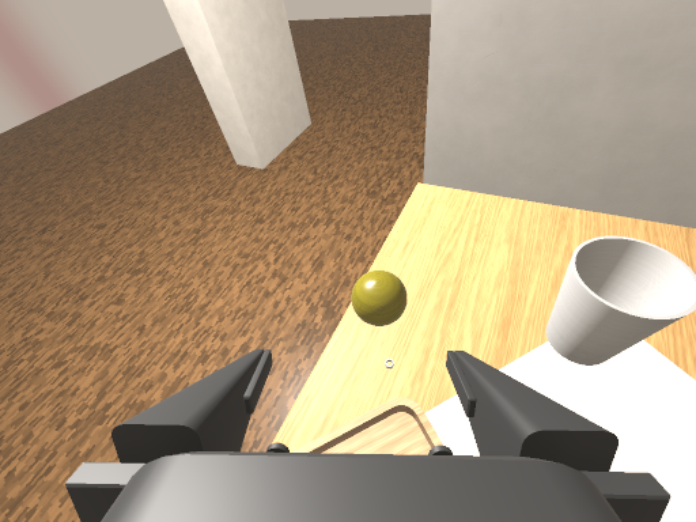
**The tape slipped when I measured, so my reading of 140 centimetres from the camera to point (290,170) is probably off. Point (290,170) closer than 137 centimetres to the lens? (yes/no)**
No

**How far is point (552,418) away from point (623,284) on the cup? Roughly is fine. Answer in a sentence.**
A straight line from point (623,284) on the cup to point (552,418) would be 33 centimetres long.

